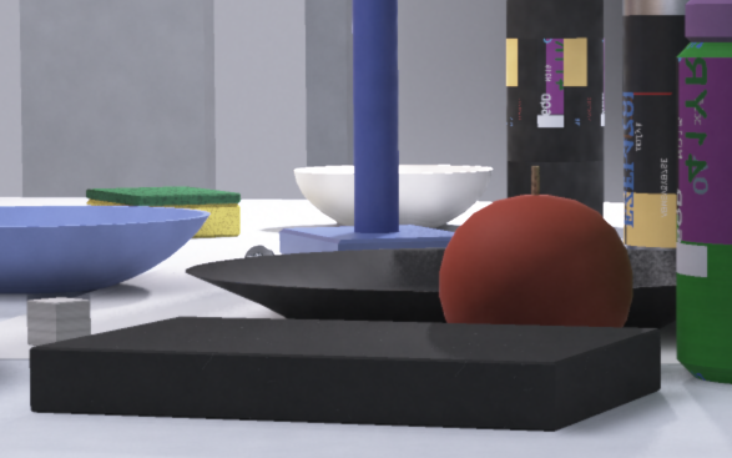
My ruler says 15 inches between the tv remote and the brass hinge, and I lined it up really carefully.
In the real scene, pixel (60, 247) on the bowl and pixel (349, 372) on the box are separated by 19.2 inches, point to point.
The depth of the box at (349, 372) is 38.8 inches.
